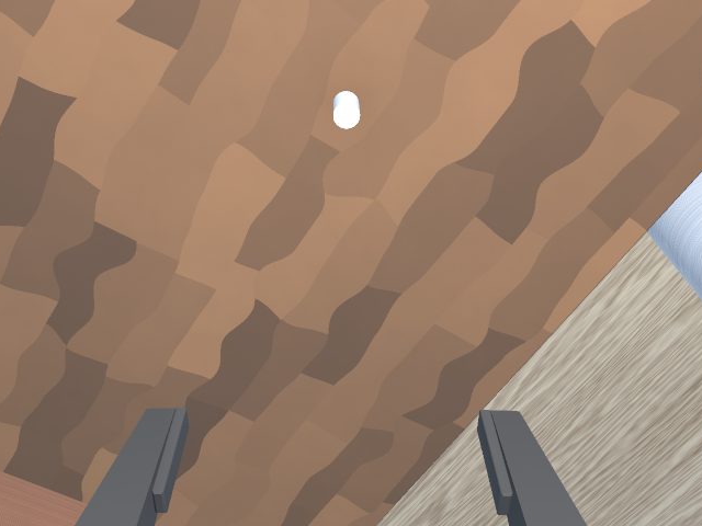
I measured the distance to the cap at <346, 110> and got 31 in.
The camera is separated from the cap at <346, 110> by 31 in.
